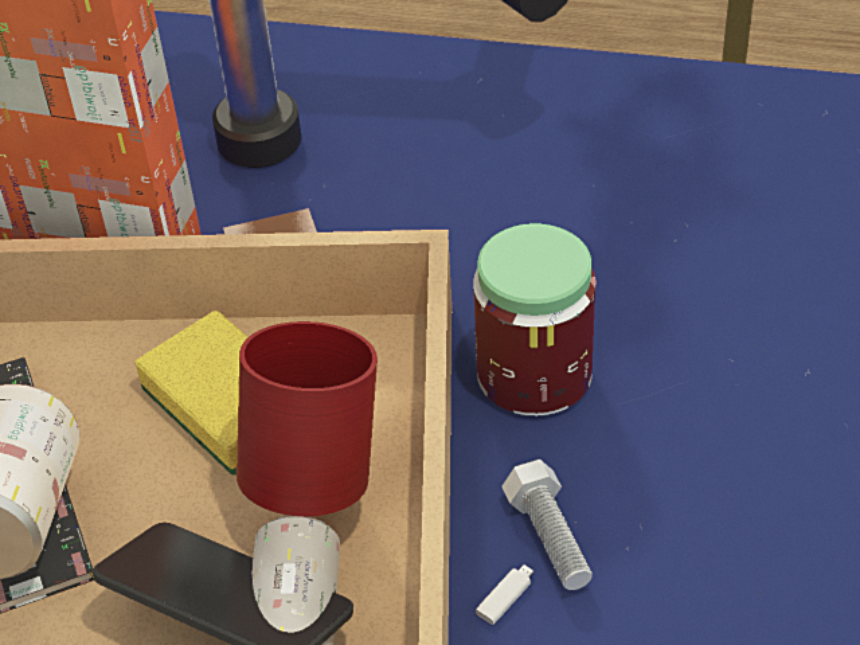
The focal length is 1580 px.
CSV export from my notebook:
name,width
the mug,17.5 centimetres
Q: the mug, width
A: 17.5 centimetres
